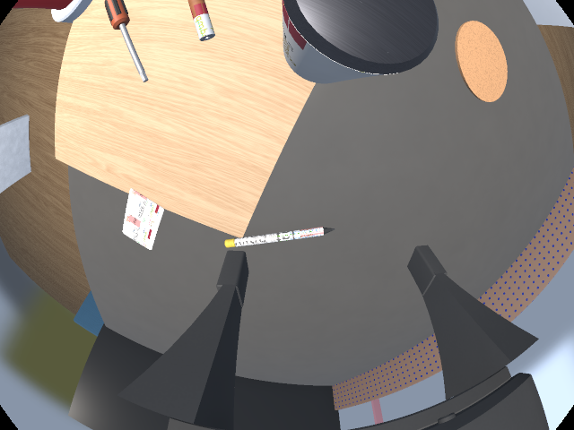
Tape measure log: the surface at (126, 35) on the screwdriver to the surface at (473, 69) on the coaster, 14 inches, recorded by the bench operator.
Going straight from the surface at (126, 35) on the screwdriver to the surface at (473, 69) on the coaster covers 14 inches.
